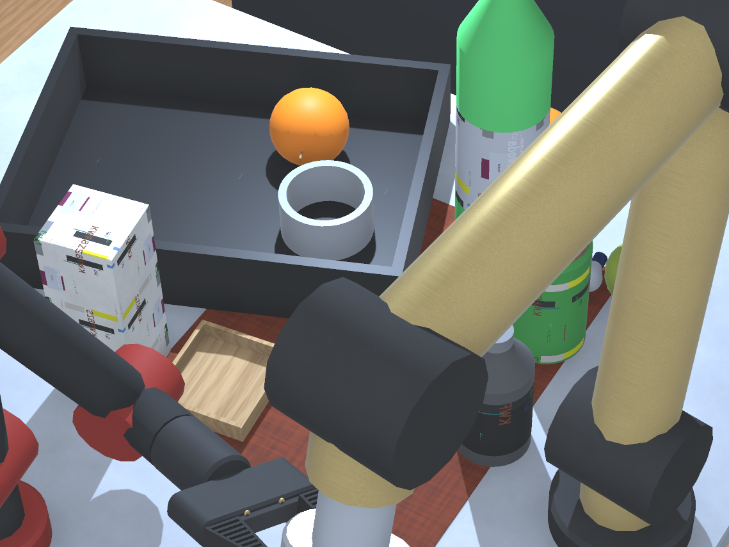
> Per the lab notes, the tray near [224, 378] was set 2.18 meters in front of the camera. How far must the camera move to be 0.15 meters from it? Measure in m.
2.03 meters
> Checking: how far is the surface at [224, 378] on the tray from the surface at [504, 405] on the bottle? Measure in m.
0.34 meters
